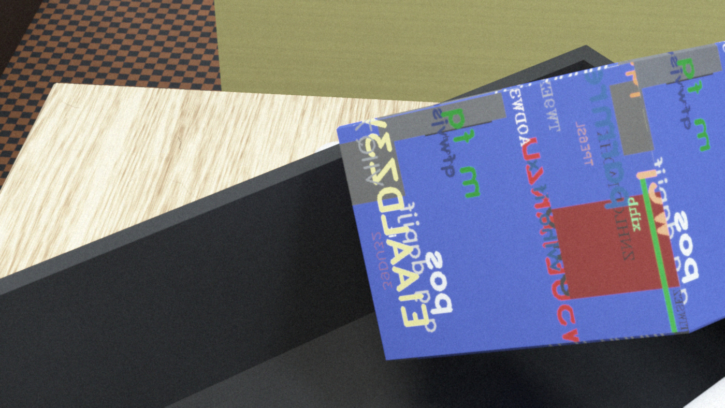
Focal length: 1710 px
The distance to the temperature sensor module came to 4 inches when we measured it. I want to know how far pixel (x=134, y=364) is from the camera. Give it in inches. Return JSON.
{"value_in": 22}
